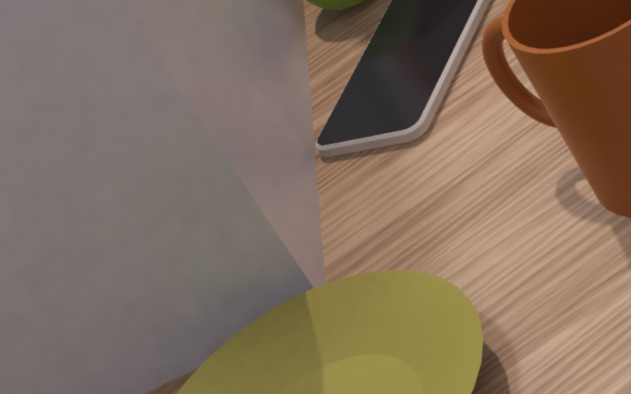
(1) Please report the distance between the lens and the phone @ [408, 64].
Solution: 1.148m from the camera.
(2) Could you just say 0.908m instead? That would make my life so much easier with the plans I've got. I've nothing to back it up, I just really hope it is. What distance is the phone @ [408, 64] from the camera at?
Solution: Around 1.148m.
